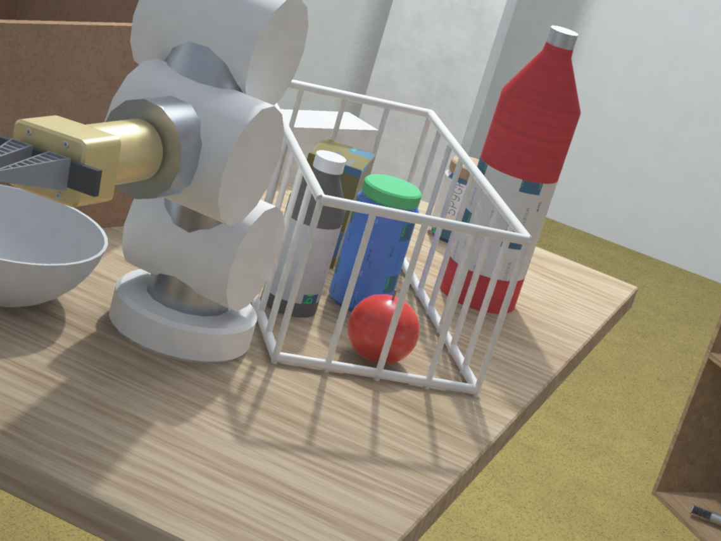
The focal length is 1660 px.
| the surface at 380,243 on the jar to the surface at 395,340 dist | 140 millimeters |
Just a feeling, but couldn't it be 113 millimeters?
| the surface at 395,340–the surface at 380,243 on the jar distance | 140 millimeters |
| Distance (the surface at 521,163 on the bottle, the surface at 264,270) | 364 millimeters |
